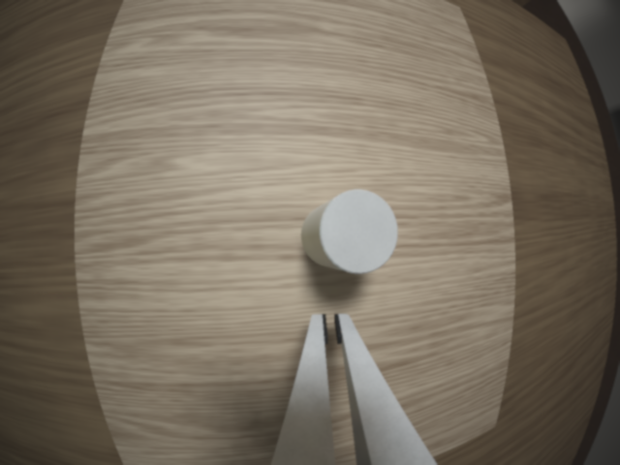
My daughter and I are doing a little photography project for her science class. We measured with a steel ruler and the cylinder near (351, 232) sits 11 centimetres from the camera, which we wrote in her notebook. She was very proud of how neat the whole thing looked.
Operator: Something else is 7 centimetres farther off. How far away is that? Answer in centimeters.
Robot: 18 centimetres
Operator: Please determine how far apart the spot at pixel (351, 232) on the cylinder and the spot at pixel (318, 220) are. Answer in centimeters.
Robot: ~1.4 centimetres
